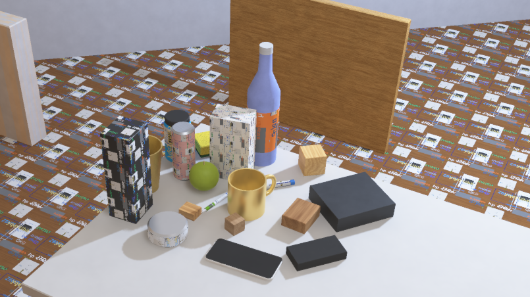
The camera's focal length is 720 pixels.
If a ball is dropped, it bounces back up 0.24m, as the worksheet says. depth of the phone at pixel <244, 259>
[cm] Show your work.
Physical span ~ 14.9 cm
Opposite edges: (211, 248), (277, 270)
Span in pixels = sqrt((277 - 211)**2 + (270 - 248)**2) = 70 px
Depth = focal length * physical span / span in pixels = 720 * 14.9 / 70 = 153.3 cm
